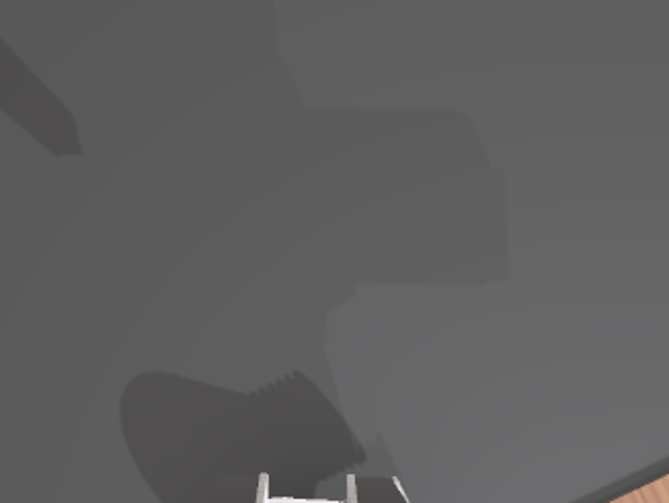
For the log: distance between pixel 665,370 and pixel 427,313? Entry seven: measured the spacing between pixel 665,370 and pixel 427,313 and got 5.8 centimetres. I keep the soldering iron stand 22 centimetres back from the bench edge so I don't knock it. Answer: 5.8 centimetres
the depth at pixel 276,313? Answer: ~19.4 centimetres
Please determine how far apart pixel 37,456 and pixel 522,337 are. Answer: ~12 centimetres
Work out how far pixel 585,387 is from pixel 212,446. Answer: ~9 centimetres
